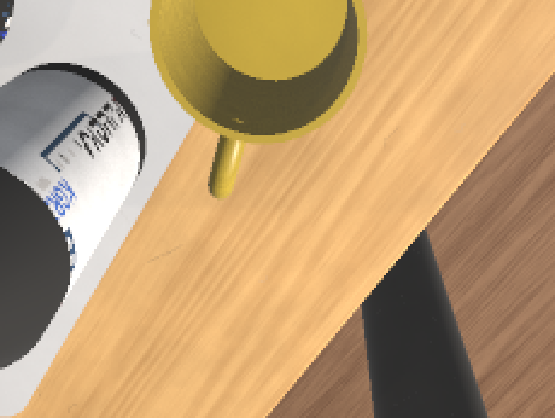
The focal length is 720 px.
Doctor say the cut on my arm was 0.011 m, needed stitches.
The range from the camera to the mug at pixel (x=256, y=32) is 0.323 m.
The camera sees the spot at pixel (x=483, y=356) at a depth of 1.323 m.
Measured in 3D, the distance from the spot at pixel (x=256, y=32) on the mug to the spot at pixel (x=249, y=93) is 0.034 m.
